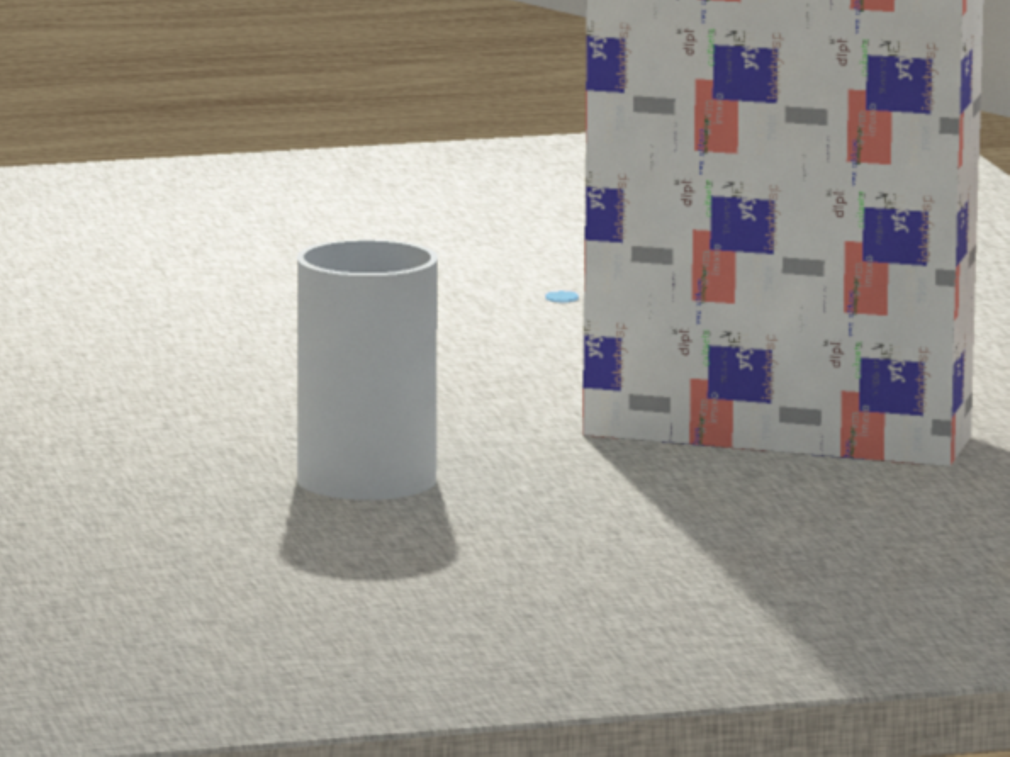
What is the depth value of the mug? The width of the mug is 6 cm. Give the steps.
True span ≈ 6.0 cm (given)
Opposite edges: (297, 369), (437, 369)
Span in the image = 437 - 297 = 140 px
Focal length ≈ 6560 px
Distance = focal length × true span / span in the image = 6560 × 6.0 / 140 = 281.1 cm
